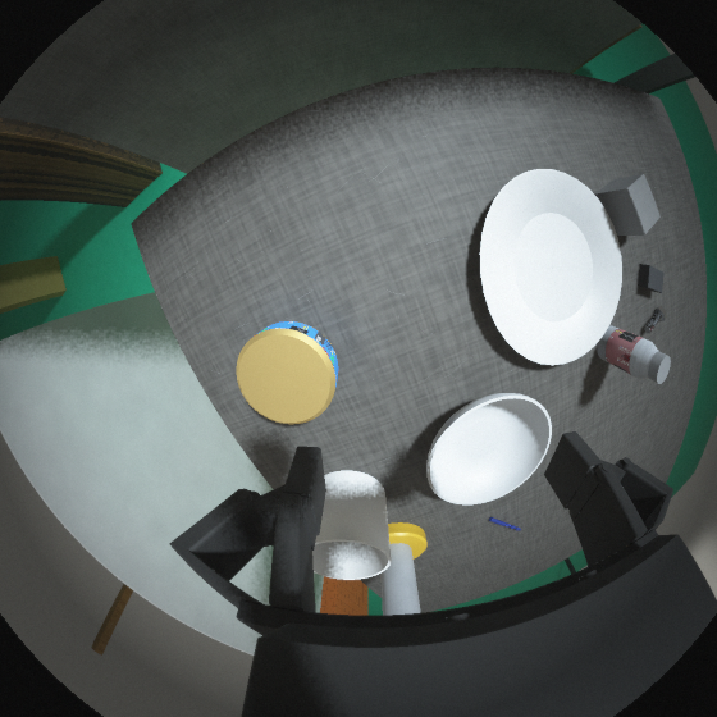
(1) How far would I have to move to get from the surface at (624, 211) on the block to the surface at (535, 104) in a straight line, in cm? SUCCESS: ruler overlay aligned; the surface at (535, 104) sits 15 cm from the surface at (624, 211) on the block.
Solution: 15 cm
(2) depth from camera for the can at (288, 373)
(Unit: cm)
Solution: about 22.2 cm
